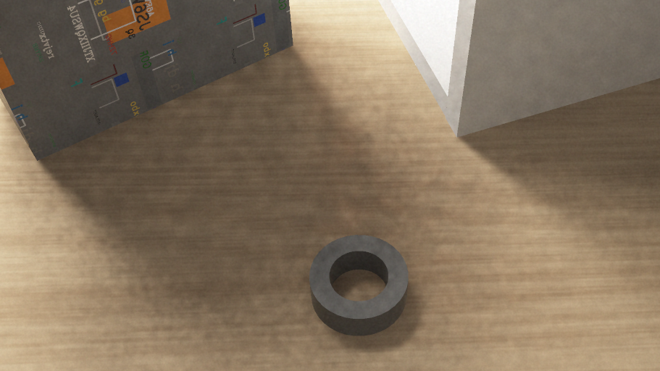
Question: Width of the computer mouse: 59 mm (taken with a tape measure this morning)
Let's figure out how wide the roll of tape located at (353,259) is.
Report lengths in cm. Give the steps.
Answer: Depth: about 44.8 cm
Edge pixels: (310, 285), (407, 285)
Apparent size = 407 - 310 = 97 px
Focal length: about 840 px
Physical size = depth * apparent size / focal length = 44.8 * 97 / 840 = 5.2 cm
